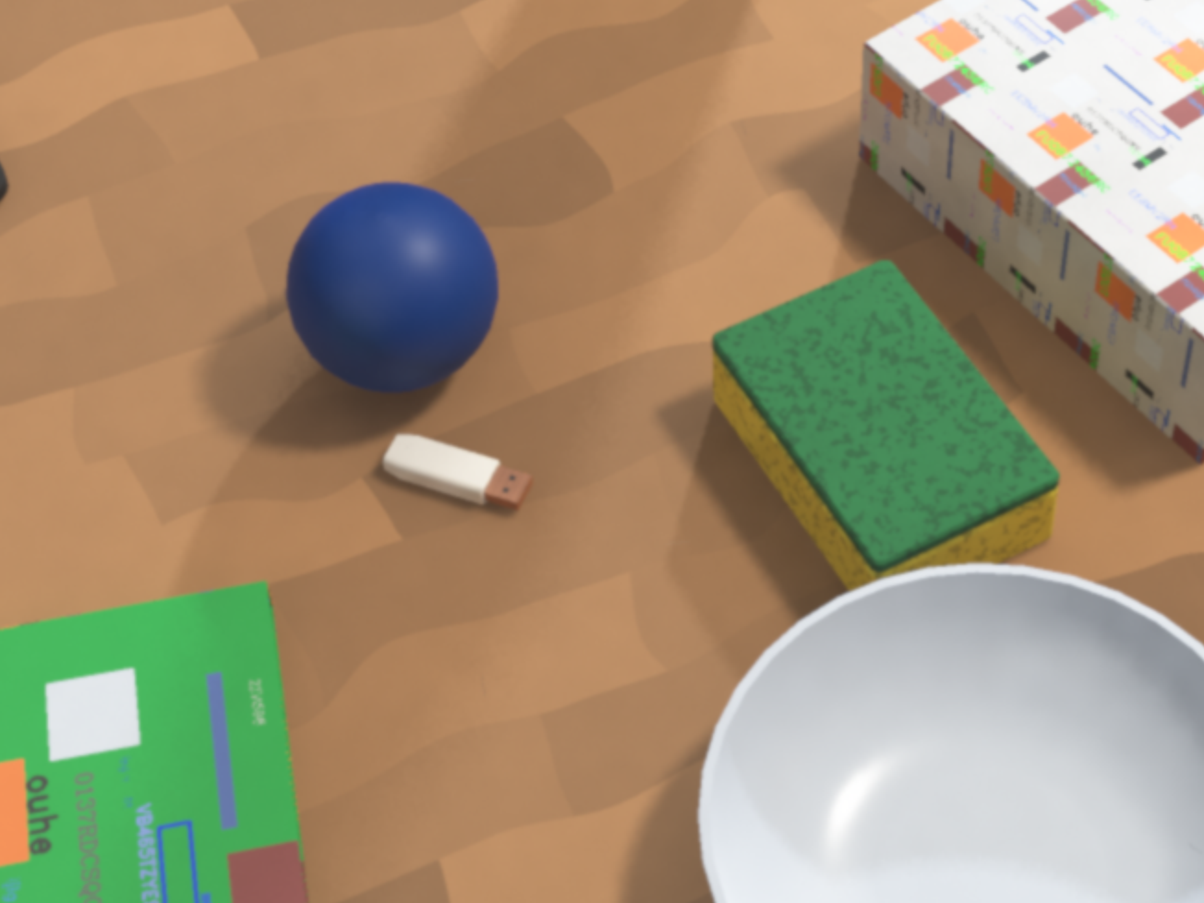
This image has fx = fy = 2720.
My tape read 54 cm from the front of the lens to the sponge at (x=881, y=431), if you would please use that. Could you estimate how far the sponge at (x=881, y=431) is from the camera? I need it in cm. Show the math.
Distance ≈ 54.0 cm, as given
There's nothing to calculate: the depth is 54.0 cm.
